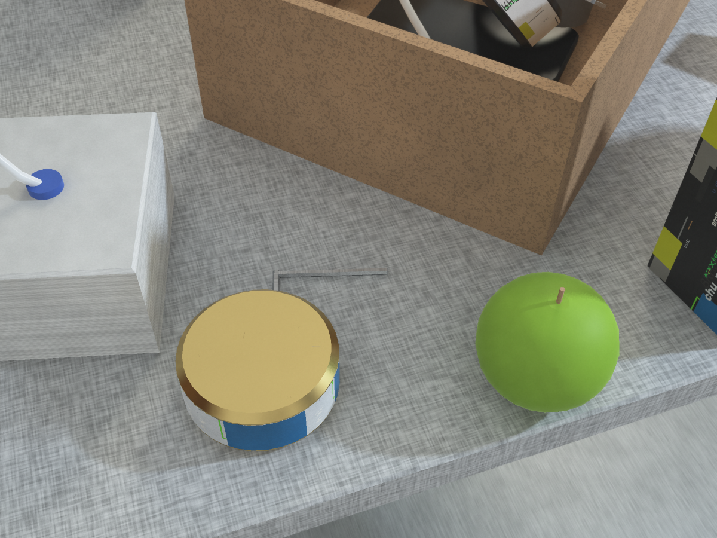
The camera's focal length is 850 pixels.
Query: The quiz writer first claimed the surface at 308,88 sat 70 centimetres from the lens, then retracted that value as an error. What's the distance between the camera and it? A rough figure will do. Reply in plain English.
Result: Measured from the camera, the surface at 308,88 is 54 centimetres away.
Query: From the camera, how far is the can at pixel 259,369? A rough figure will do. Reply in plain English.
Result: The camera is separated from the can at pixel 259,369 by 43 centimetres.
